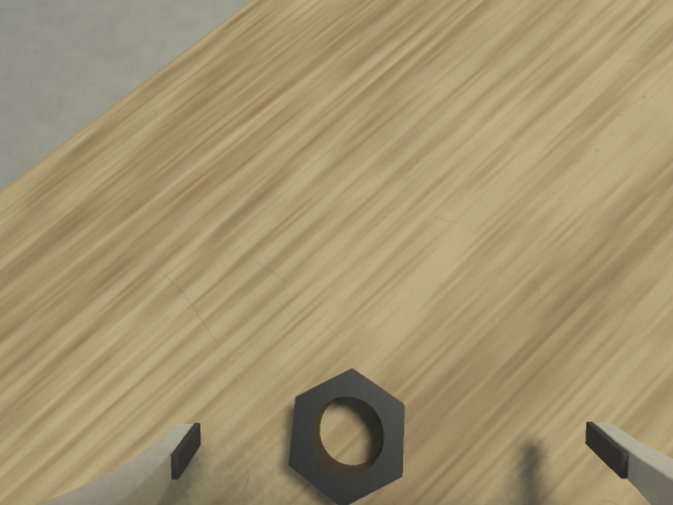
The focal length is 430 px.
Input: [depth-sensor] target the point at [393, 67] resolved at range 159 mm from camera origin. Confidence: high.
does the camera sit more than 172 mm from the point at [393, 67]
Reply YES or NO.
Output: NO
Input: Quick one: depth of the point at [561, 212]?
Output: It's 135 mm away.
